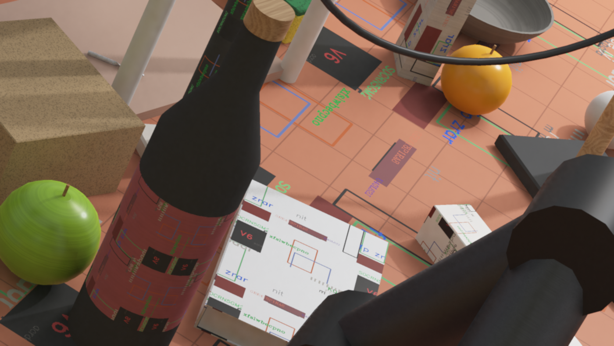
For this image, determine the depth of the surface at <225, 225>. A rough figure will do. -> 1.4 m.
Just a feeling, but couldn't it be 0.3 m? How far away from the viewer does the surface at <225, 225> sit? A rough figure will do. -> 1.4 m.
